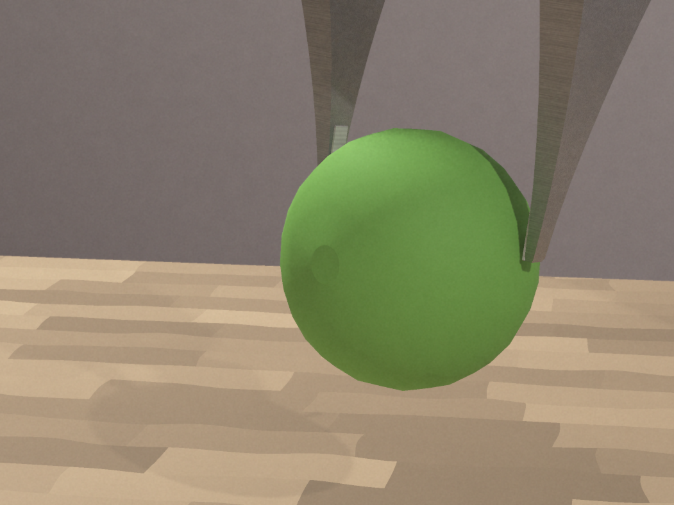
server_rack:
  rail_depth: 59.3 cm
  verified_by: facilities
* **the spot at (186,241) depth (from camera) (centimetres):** 348.3
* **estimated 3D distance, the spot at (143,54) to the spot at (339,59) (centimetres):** 302
